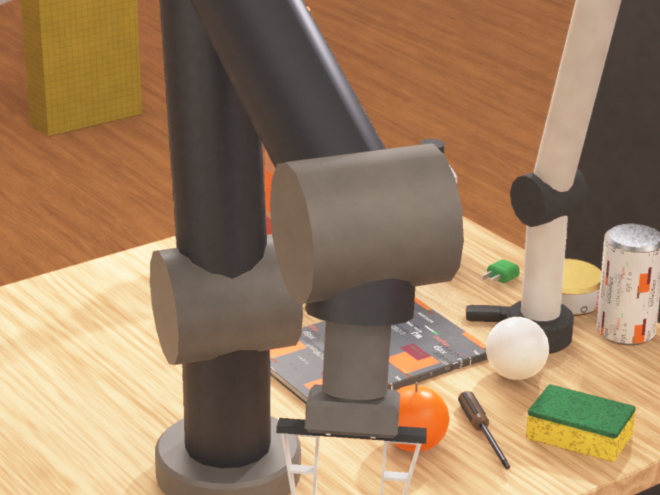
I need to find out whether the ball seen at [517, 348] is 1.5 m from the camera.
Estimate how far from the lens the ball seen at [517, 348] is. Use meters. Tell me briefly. 1.82 m, roughly.
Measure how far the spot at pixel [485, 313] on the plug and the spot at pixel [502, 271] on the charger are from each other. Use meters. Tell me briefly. approx 0.1 m
